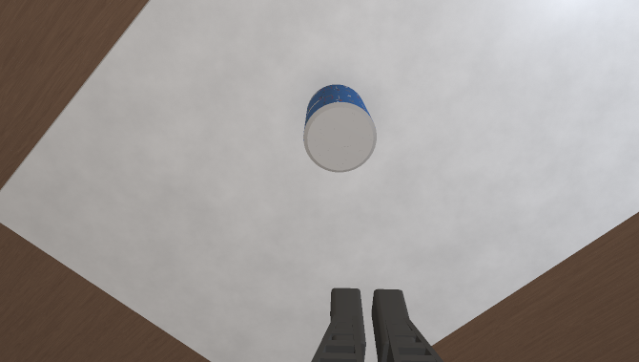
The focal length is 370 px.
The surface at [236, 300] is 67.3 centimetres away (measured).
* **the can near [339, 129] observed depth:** 41.1 centimetres.
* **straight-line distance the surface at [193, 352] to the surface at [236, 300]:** 169.8 centimetres.
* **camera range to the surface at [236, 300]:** 67.3 centimetres.
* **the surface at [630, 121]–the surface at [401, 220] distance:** 36.6 centimetres.
